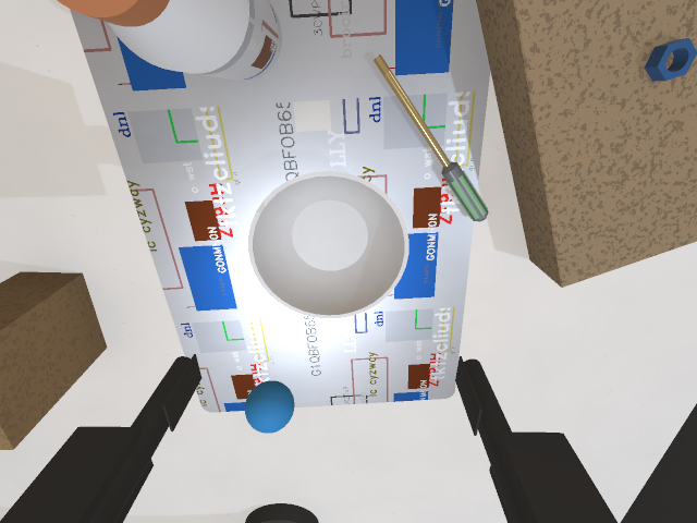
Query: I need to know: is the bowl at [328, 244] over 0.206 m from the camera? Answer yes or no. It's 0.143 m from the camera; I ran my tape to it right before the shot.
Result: No.
